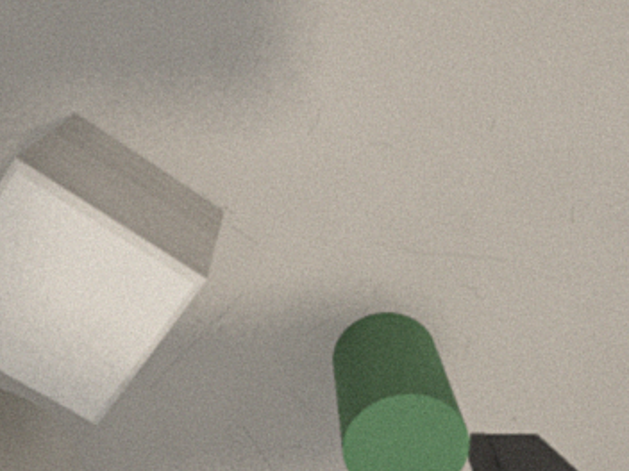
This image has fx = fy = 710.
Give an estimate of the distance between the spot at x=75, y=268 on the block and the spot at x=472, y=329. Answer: Around 4 inches.
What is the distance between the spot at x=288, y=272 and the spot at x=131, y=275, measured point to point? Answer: ~2 inches
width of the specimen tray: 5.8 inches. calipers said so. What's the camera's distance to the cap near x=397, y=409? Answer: It's about 5 inches away.
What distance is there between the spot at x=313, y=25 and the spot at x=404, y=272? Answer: 2 inches
